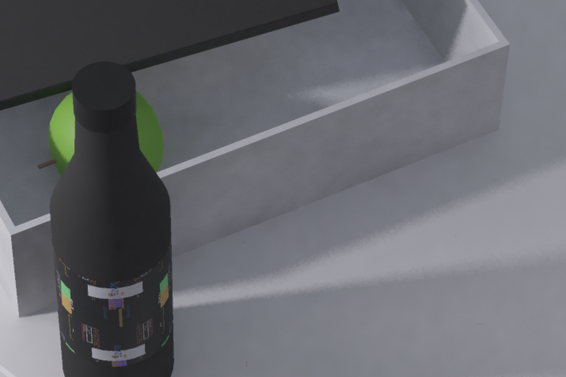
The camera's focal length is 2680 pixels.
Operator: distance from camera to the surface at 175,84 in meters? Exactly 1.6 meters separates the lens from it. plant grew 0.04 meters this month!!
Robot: 1.6 meters.
